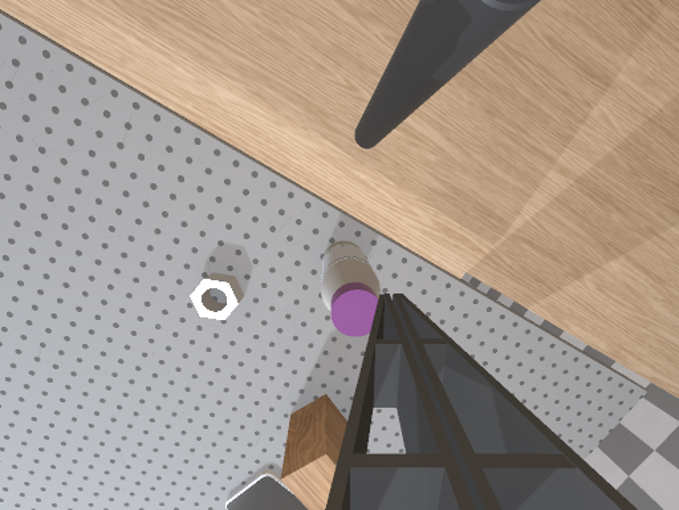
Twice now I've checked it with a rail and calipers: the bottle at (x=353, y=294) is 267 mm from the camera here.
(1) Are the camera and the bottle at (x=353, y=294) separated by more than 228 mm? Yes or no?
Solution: Yes.
